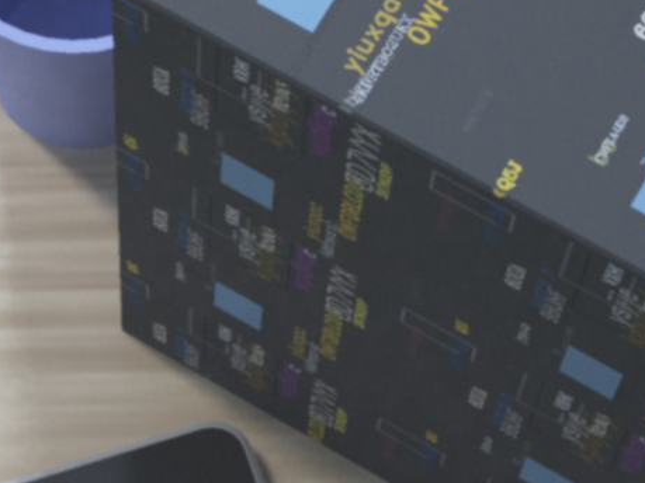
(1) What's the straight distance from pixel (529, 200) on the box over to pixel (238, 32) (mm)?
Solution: about 63mm
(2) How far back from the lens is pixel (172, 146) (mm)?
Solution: about 687mm
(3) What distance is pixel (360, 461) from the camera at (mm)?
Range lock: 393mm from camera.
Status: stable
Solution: 393mm
